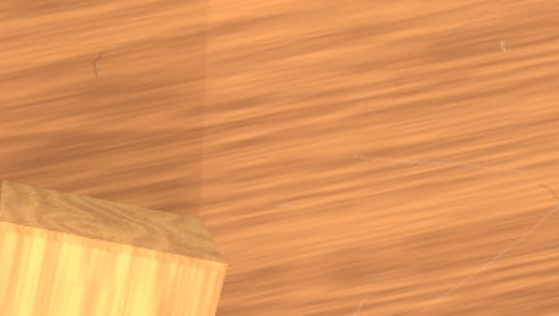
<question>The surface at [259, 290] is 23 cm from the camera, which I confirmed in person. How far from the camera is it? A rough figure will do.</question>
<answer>23 cm</answer>
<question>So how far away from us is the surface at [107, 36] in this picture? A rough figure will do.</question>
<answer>21 cm</answer>
